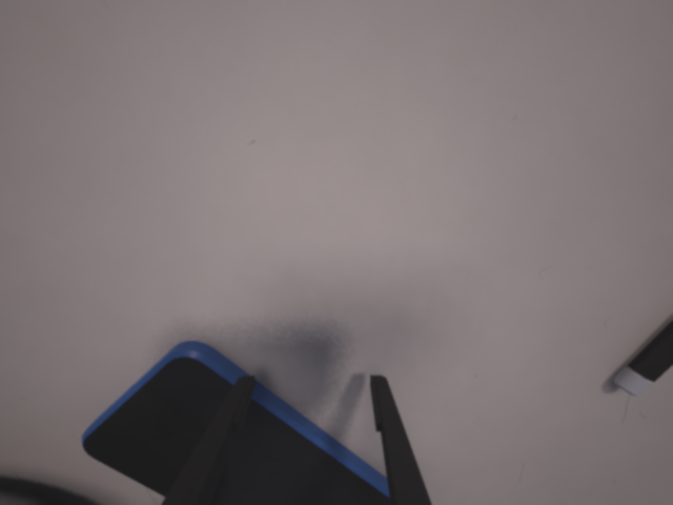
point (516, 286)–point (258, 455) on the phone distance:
12.3 cm.
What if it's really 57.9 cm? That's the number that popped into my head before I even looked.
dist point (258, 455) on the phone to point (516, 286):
12.3 cm.
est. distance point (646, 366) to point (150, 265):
18.7 cm.
